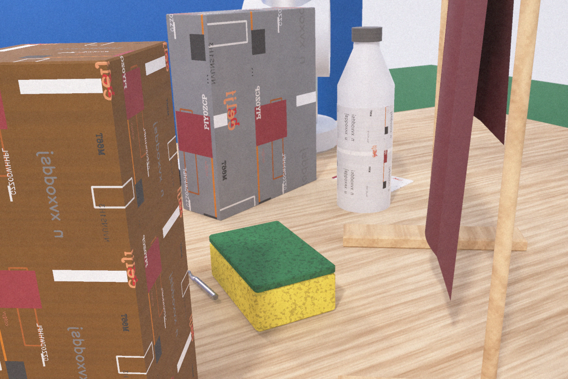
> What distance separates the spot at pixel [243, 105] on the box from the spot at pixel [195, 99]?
50 mm.
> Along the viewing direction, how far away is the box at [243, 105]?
577 mm.
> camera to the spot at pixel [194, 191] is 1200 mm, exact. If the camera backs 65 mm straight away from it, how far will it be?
1265 mm.
